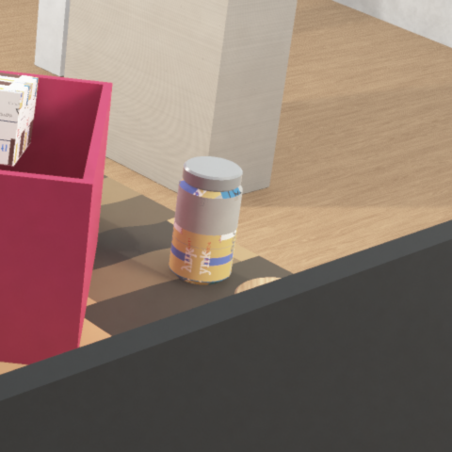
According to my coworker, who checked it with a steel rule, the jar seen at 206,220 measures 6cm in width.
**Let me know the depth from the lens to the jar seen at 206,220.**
133cm

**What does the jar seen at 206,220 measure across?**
6cm

